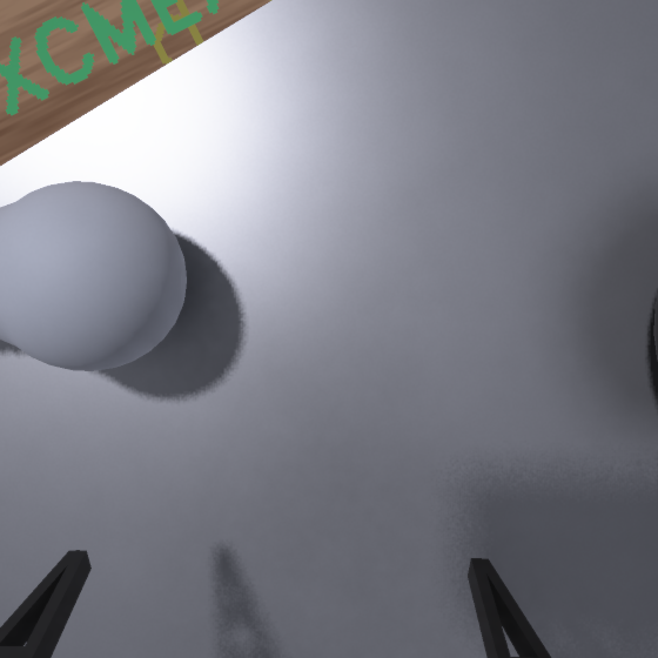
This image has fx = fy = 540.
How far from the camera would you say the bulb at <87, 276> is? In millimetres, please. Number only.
116

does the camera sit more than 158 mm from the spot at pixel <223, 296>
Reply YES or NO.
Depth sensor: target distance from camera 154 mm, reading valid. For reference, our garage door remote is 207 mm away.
NO

